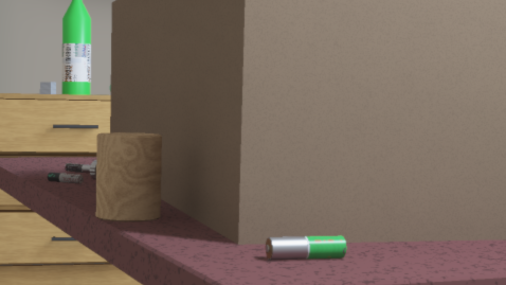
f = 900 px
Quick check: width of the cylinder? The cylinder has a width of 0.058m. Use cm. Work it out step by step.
Actual size ≈ 5.8 cm (from the question)
There's nothing to calculate: the width is 5.8 cm.
